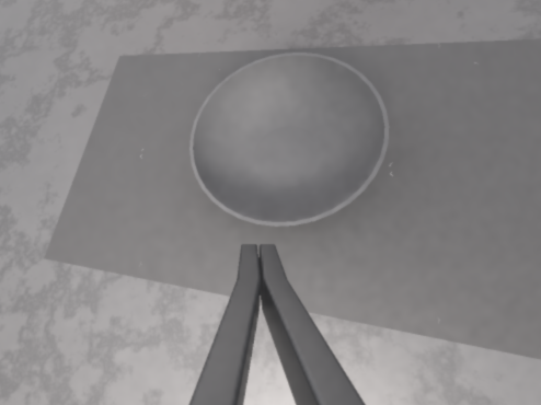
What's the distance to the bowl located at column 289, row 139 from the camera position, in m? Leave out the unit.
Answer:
0.292
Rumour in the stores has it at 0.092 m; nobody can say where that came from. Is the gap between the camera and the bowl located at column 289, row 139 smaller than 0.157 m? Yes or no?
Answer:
no
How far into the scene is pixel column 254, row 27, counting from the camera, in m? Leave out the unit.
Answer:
0.353
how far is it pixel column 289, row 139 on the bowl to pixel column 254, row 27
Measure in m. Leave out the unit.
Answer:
0.161
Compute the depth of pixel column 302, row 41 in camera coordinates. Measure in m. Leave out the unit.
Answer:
0.335
